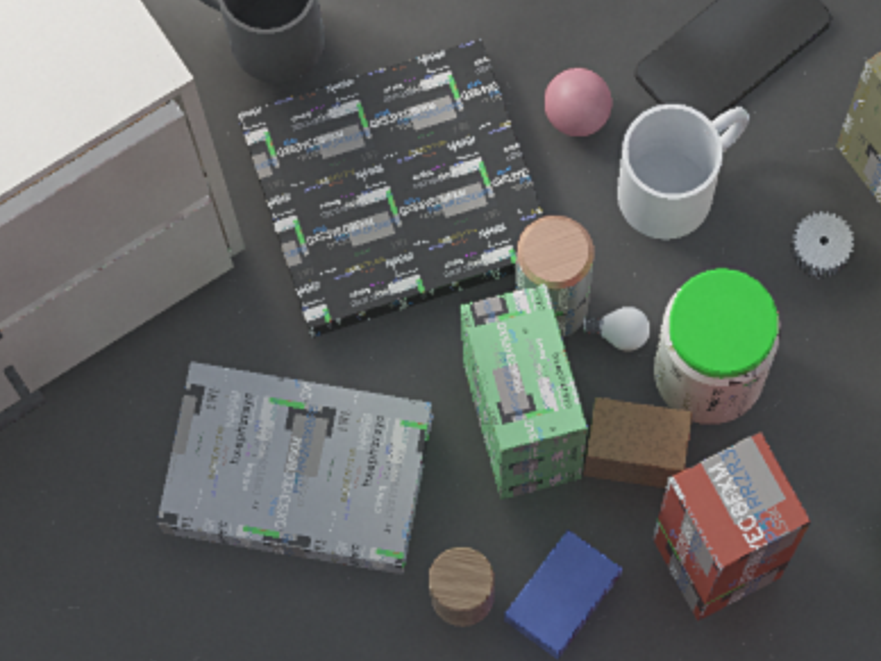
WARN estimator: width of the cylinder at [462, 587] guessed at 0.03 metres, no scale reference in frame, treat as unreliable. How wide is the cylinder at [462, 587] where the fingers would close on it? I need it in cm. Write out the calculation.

Distance ~ 184.4 cm
Edges: (430, 587), (493, 587)
Size in the image = 493 - 430 = 63 px
Focal length ~ 2650 px
Real size = distance * size in the image / focal length = 184.4 * 63 / 2650 = 4.4 cm
